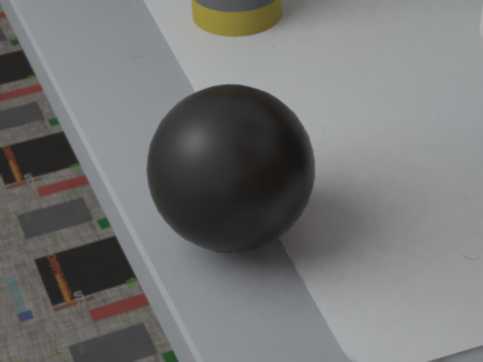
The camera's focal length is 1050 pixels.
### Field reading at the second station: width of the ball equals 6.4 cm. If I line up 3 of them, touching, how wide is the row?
19.2 cm

